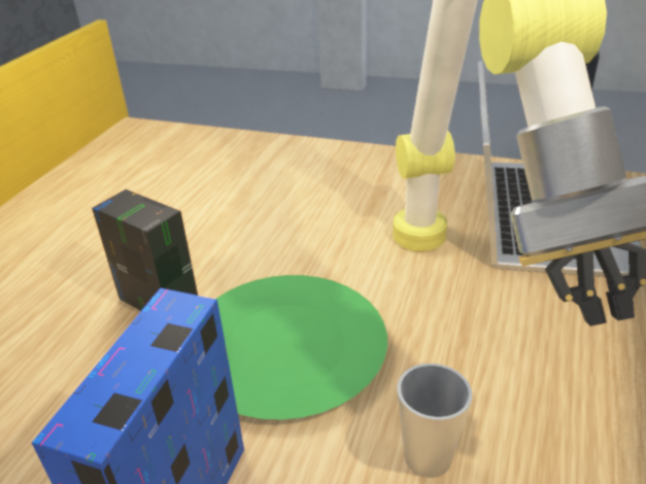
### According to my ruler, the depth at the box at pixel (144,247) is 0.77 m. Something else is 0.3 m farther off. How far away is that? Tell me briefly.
Going by the figure you gave, it's 1.07 m.

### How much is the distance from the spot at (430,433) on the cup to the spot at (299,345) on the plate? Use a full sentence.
Taking depth into account, the spot at (430,433) on the cup and the spot at (299,345) on the plate are 0.253 m apart.

